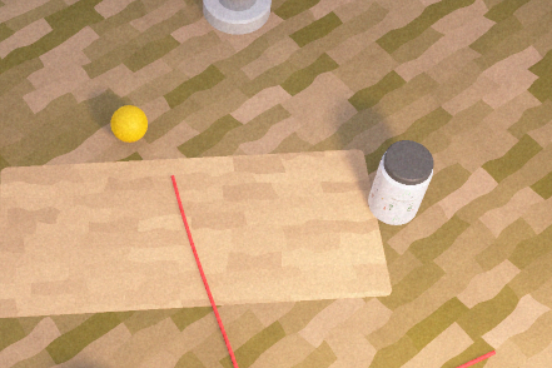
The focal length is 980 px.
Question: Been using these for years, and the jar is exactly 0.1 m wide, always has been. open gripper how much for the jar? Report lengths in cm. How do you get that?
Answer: Actual size = 10.0 cm (as stated)
There's nothing to calculate: the width is 10.0 cm.
